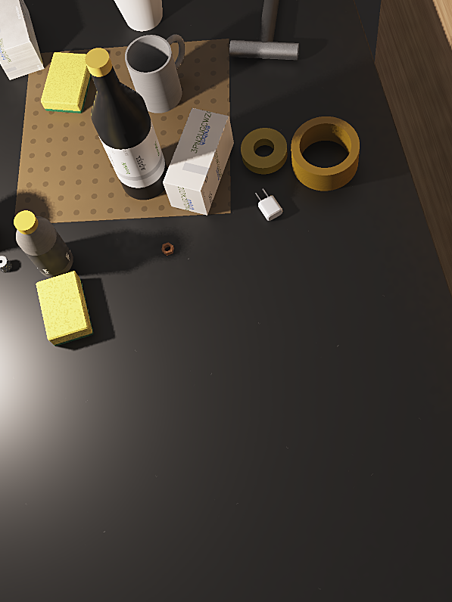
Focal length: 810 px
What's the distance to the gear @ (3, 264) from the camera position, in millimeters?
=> approx. 1213 mm
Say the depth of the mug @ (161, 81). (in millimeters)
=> approx. 1229 mm
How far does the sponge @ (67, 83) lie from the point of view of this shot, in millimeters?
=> approx. 1308 mm
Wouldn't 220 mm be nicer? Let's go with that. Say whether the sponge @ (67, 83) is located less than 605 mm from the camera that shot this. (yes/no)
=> no
